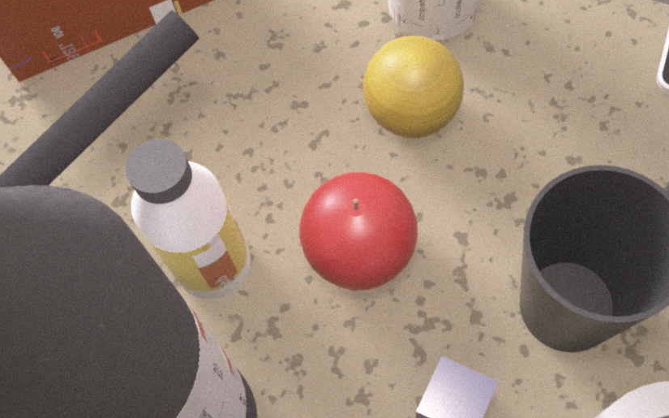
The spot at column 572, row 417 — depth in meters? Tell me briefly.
Estimated at 0.473 m.
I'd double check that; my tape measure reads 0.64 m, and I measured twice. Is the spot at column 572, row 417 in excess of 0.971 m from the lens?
No
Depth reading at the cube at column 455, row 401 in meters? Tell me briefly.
That's 0.606 m.
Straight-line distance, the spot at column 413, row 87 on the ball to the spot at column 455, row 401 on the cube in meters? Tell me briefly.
Straight line: 0.26 m.
